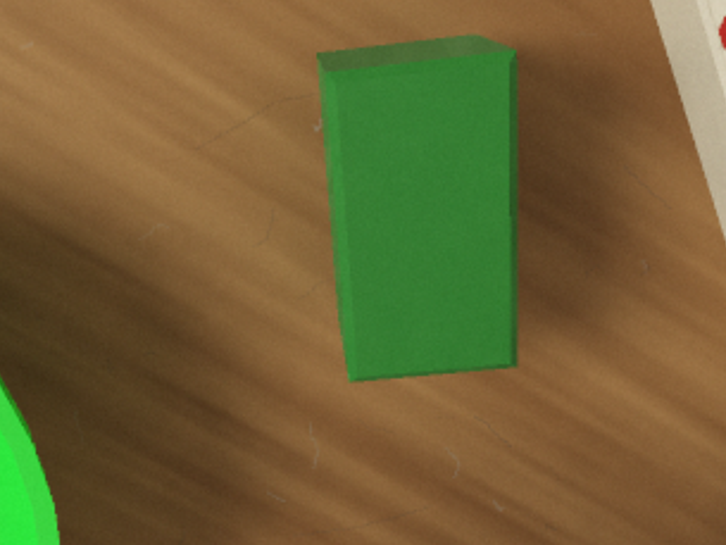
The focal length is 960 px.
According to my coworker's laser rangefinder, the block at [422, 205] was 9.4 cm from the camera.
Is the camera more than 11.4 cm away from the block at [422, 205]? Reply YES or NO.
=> NO
